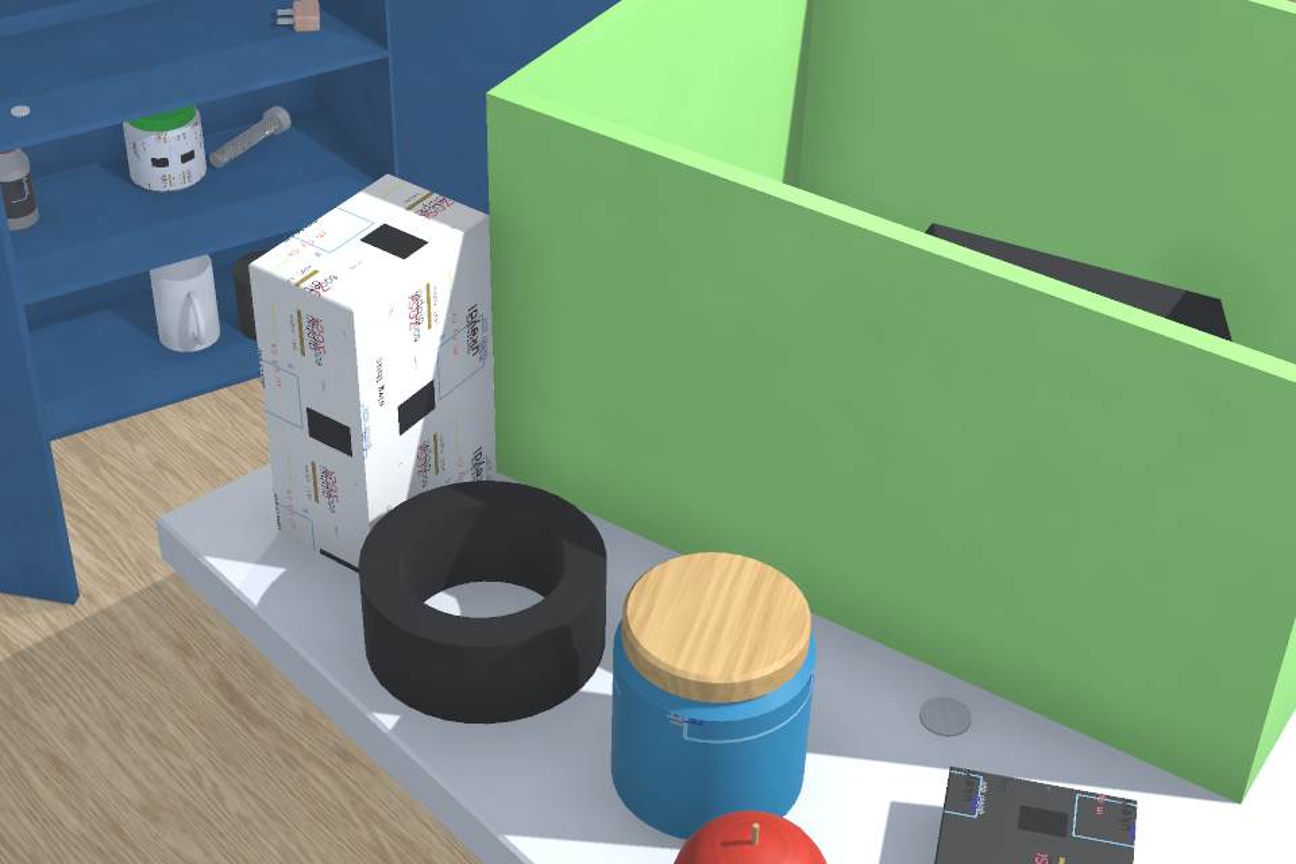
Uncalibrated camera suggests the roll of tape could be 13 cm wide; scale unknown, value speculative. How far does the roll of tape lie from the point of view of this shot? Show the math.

Physical size ≈ 10.8 cm
Edge pixels: (362, 602), (605, 602)
Size in the image = 605 - 362 = 243 px
Focal length ≈ 2130 px
Distance from the camera = focal length · physical size / size in the image = 2130 · 10.8 / 243 = 94.7 cm
